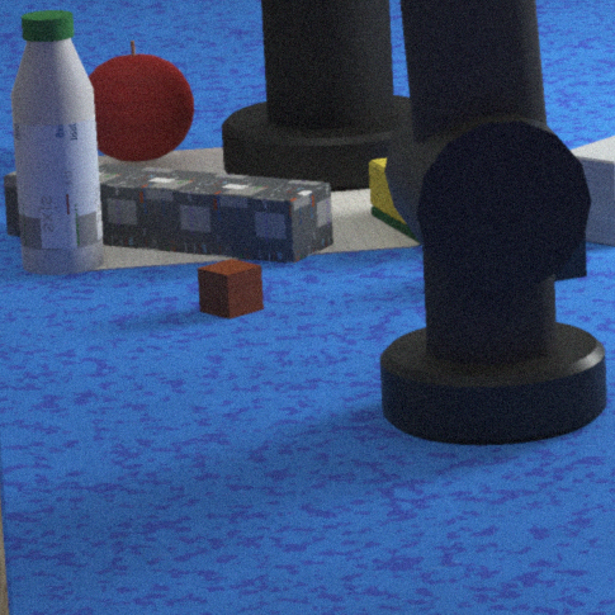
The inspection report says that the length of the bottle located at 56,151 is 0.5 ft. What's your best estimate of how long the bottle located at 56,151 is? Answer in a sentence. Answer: It's 0.5 ft long.
